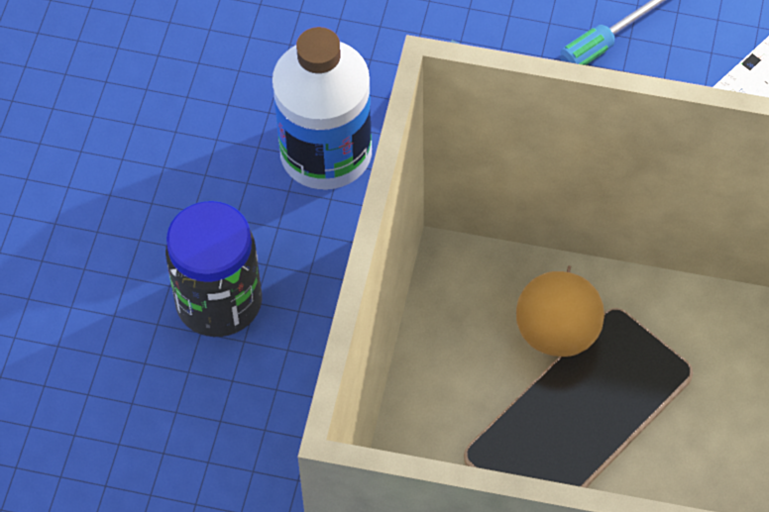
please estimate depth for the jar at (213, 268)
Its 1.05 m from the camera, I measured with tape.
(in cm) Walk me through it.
Depth ≈ 105.0 cm (as stated)
So the depth is 105.0 cm.
